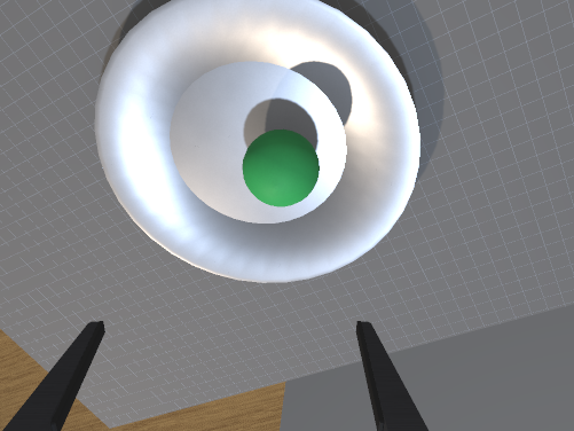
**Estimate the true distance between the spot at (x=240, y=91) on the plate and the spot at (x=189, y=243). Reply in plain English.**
The direct distance between the spot at (x=240, y=91) on the plate and the spot at (x=189, y=243) works out to 10.9 cm.

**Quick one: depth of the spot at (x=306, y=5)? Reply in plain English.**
Measured from the camera, the spot at (x=306, y=5) is 24.3 cm away.

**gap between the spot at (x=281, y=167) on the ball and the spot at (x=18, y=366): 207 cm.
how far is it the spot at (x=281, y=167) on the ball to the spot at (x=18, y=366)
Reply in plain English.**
In the real scene, the spot at (x=281, y=167) on the ball and the spot at (x=18, y=366) are separated by 207 cm, point to point.

